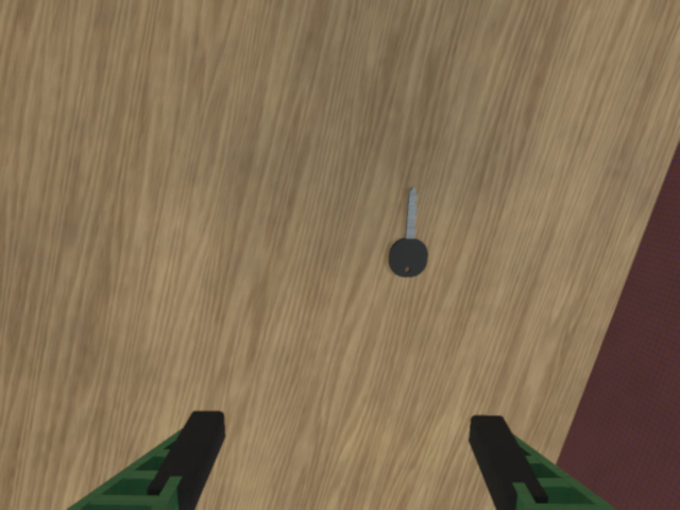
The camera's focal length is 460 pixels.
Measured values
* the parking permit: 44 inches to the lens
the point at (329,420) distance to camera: 13 inches
